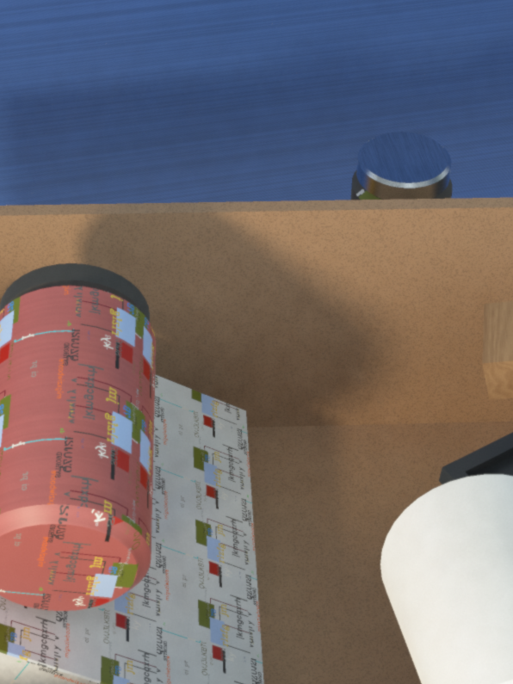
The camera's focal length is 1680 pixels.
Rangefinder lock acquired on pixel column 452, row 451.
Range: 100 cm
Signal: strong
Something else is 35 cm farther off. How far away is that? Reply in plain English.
That would be 135 cm.
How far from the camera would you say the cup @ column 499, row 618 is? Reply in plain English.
The depth is 64.8 cm.
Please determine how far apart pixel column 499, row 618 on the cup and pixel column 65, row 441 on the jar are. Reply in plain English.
It comes to 20.5 cm.
